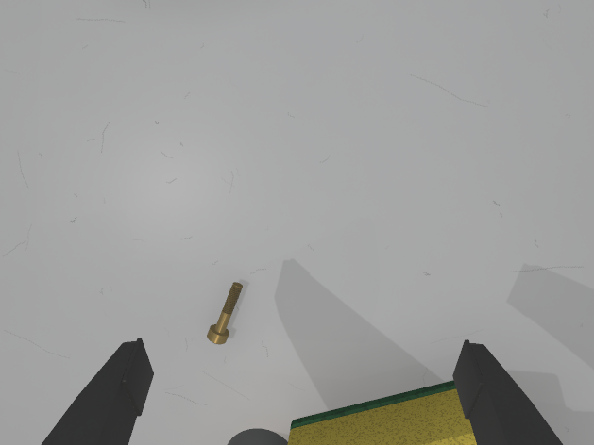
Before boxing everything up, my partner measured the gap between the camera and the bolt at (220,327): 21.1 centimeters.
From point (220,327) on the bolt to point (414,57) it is 14.9 centimeters.
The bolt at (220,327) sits 21.1 centimeters from the camera.
